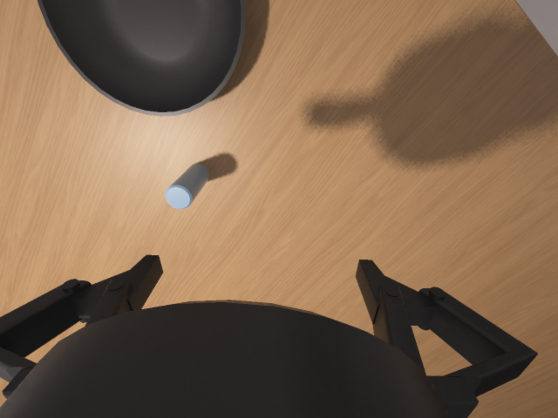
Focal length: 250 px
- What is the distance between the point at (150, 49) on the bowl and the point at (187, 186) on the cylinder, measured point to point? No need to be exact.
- 4 in.
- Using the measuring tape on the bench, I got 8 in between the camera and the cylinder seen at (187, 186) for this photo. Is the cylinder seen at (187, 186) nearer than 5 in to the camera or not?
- No.
